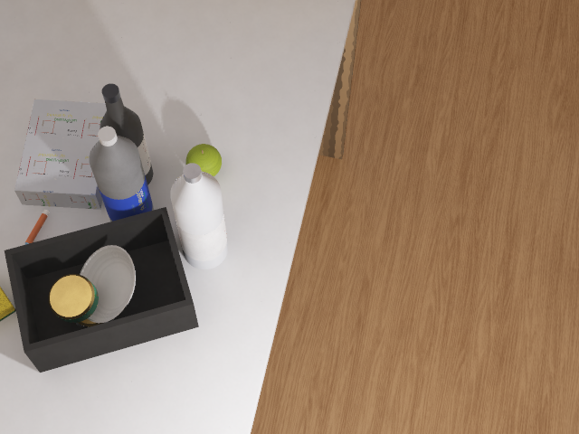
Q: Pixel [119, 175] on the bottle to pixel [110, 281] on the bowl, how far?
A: The straight-line distance between pixel [119, 175] on the bottle and pixel [110, 281] on the bowl is 22 cm.
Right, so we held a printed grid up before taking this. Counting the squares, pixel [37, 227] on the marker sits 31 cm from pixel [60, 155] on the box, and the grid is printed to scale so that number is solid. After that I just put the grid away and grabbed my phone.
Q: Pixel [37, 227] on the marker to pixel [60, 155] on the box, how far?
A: The Euclidean distance from pixel [37, 227] on the marker to pixel [60, 155] on the box measures 31 cm.
